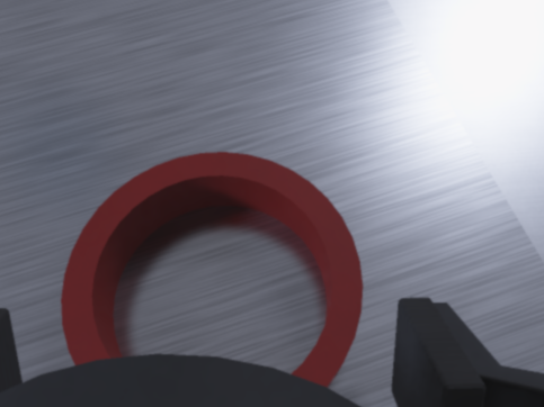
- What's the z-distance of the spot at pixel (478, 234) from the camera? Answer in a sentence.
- The spot at pixel (478, 234) sits about 205 mm away.
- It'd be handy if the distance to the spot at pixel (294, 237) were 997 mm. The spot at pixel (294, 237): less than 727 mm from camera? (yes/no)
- Yes
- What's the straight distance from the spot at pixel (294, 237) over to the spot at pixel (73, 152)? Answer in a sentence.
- It's about 98 mm.
